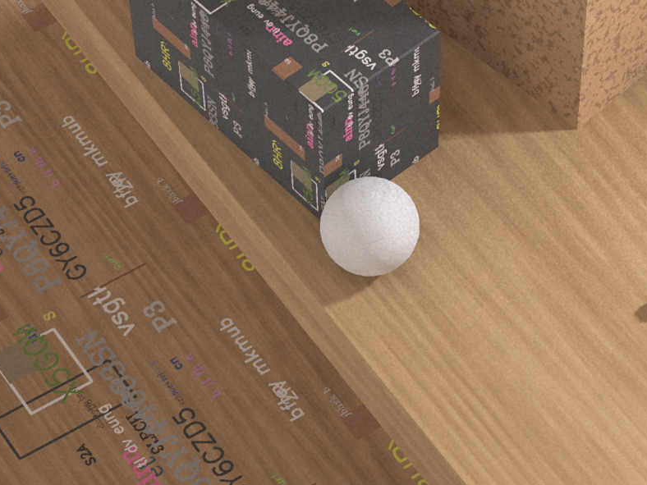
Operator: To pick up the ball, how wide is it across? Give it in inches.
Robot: It measures about 1.5 inches.
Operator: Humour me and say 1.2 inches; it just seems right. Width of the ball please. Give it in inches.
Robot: 1.5 inches wide.
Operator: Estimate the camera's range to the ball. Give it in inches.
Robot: It's roughly 42.3 inches from the lens.
